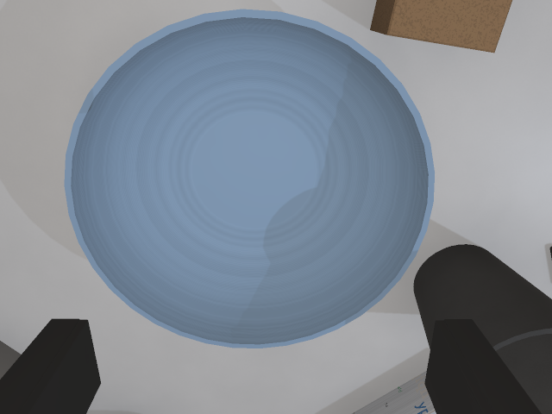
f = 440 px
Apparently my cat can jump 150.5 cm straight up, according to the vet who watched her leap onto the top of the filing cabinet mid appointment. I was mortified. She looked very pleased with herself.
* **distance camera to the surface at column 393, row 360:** 32.4 cm
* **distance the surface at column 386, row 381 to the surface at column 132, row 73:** 27.6 cm
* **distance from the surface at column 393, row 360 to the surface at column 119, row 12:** 28.6 cm
